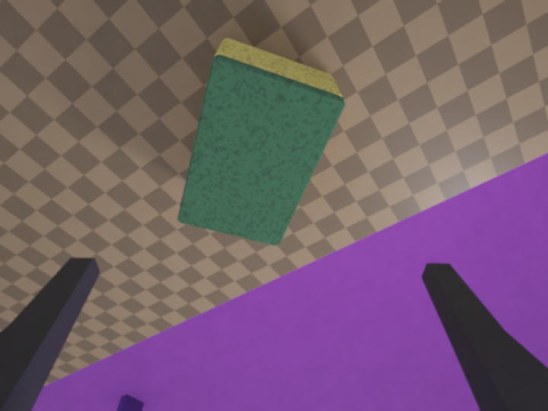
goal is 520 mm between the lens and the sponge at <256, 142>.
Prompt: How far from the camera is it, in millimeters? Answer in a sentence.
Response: Measured from the camera, the sponge at <256, 142> is 164 mm away.

